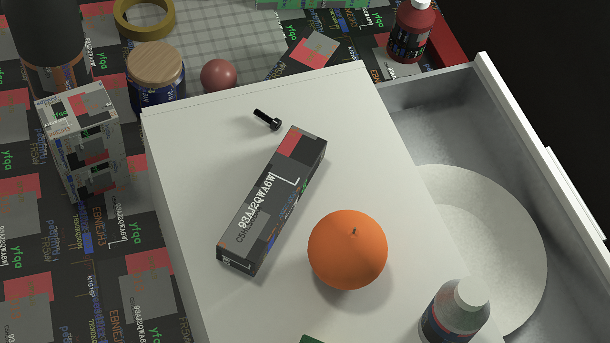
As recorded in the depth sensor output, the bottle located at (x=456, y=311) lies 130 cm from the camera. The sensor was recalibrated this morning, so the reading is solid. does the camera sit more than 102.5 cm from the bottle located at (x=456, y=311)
yes

